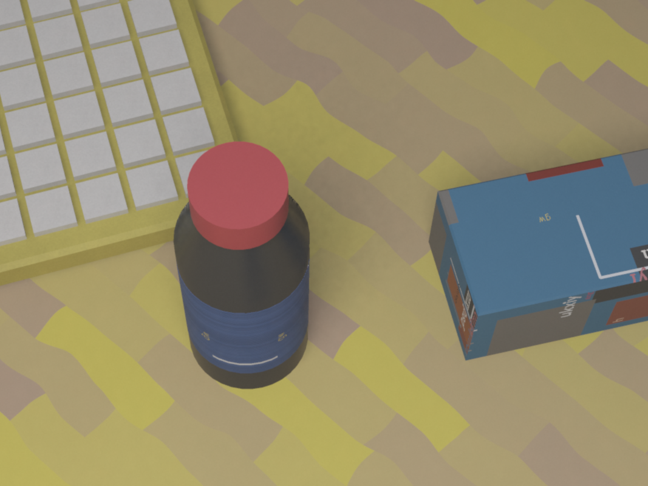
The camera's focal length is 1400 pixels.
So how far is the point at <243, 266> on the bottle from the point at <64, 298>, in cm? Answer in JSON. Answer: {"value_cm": 11.6}
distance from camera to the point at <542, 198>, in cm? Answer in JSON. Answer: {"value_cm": 49.2}
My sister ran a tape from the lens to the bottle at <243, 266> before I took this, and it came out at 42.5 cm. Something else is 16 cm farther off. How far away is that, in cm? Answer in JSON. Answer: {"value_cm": 58.5}
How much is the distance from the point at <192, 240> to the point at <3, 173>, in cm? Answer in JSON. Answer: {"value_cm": 12.4}
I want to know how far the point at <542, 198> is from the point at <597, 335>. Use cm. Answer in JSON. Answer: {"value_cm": 5.8}
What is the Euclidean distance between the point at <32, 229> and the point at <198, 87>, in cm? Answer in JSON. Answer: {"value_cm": 8.6}
